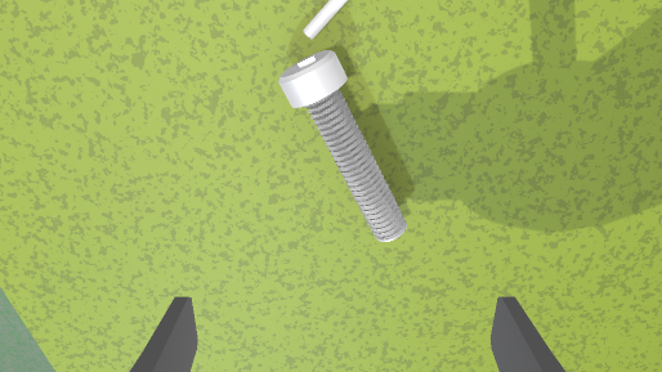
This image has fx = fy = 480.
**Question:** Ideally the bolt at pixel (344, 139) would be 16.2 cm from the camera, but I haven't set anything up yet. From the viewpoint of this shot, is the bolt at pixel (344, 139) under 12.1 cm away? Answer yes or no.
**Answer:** No

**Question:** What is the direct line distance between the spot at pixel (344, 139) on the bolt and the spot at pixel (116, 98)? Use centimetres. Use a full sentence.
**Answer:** The 3D distance between the spot at pixel (344, 139) on the bolt and the spot at pixel (116, 98) comes to 9.9 cm.

